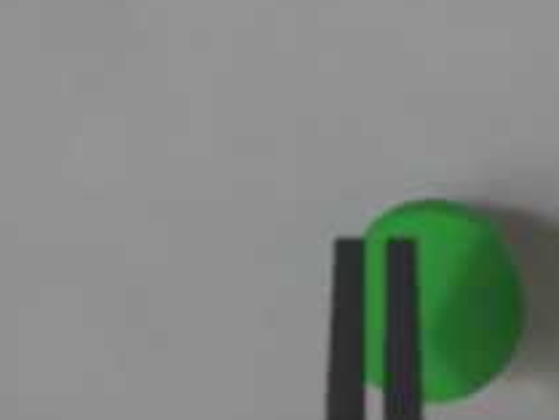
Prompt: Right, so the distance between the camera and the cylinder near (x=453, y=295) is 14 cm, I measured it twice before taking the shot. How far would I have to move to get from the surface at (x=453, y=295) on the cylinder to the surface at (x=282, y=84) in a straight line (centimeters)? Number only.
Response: 4

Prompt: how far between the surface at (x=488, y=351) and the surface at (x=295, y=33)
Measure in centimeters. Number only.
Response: 5

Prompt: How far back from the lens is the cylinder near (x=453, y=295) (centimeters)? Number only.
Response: 14

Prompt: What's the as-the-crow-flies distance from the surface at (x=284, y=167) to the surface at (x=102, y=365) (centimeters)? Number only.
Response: 4

